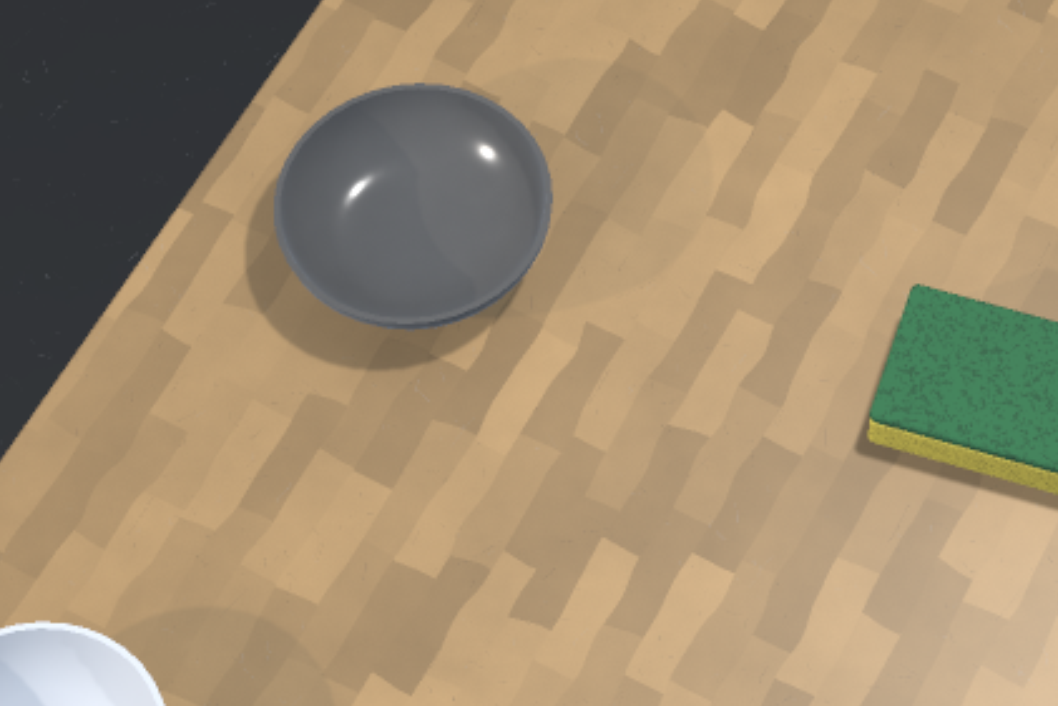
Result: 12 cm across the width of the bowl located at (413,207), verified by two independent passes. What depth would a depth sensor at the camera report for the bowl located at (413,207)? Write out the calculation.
Actual size ≈ 12.0 cm (given)
Edges: (275, 206), (551, 206)
Size in pixels = 551 - 275 = 276 px
Focal length ≈ 2920 px
Distance = focal length × actual size / size in pixels = 2920 × 12.0 / 276 = 127.0 cm
